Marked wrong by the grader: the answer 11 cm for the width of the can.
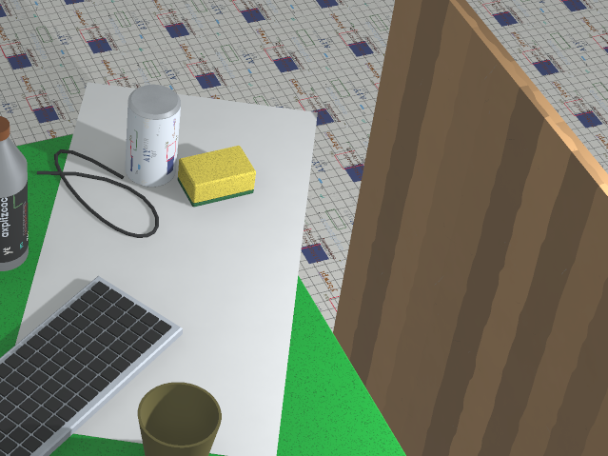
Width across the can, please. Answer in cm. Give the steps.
Distance ~ 206.3 cm
Edge pixels: (127, 134), (178, 137)
Apparent size = sqrt((178 - 127)**2 + (137 - 134)**2) = 51 px
Focal length ~ 1650 px
Actual size = distance * apparent size / focal length = 206.3 * 51 / 1650 = 6.4 cm
